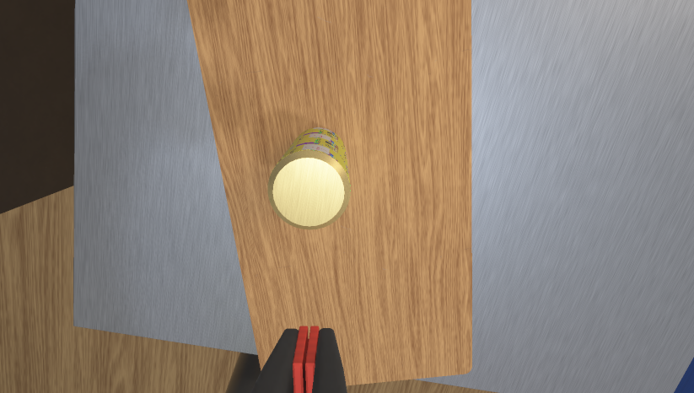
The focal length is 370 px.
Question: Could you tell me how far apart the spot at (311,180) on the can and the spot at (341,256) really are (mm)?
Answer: 179

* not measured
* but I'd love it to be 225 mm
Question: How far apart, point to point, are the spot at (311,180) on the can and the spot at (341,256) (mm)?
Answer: 179

